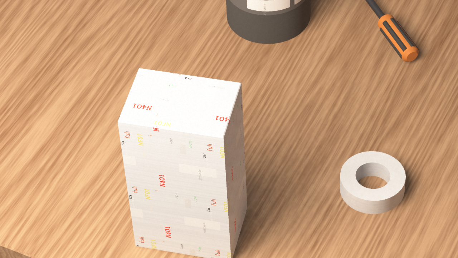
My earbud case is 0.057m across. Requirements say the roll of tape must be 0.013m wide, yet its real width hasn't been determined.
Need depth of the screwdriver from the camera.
approximately 1.407m

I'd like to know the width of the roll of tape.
approximately 0.059m

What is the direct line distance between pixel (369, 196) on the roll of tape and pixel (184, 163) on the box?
approximately 0.199m

